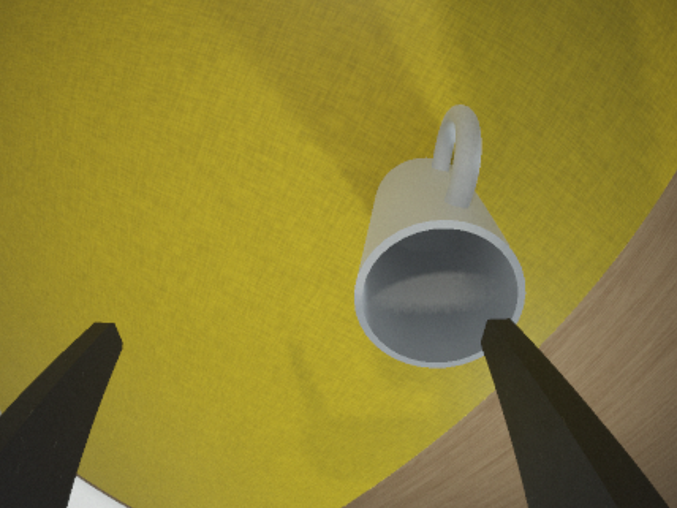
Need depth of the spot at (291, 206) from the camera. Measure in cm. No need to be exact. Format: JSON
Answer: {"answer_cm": 24}
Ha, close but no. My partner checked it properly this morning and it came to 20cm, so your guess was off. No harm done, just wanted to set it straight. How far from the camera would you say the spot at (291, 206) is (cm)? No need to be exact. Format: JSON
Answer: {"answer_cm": 20}
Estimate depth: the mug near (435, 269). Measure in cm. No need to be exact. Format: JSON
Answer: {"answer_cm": 18}
